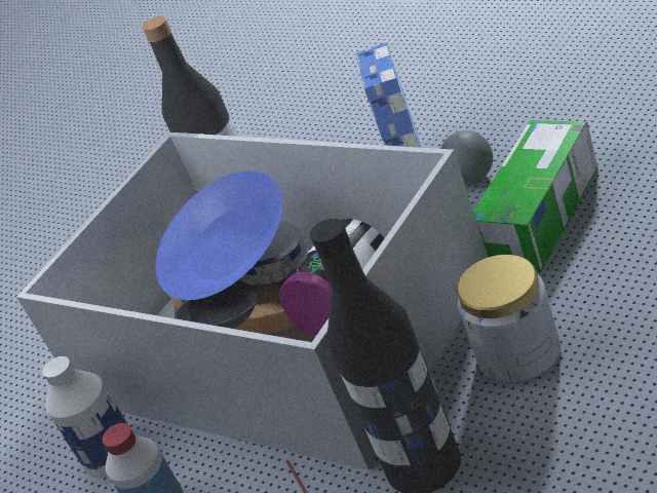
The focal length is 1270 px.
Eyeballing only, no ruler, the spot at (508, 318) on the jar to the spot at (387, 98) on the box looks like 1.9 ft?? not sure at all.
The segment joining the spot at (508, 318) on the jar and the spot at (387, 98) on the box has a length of 1.2 ft.
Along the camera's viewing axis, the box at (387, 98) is 4.9 ft out.
